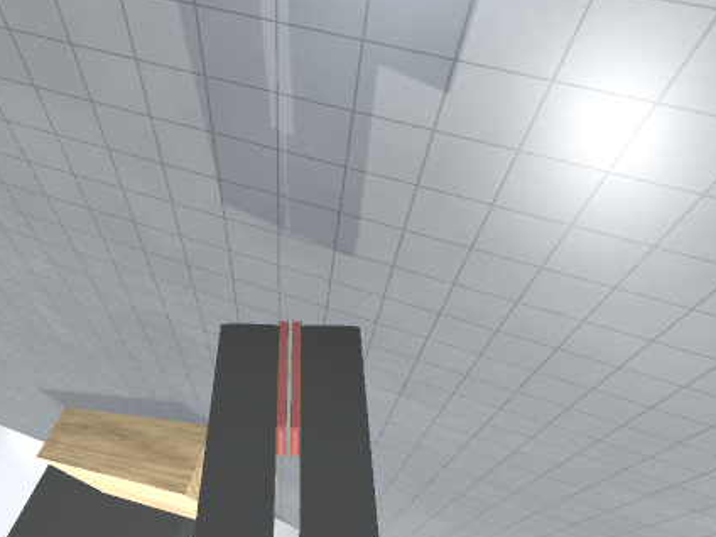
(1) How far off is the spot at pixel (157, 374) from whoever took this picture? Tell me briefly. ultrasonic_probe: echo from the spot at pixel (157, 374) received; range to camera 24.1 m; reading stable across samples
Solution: It looks closer to 24.1 centimetres, so I'd double-check that 24.1 m.
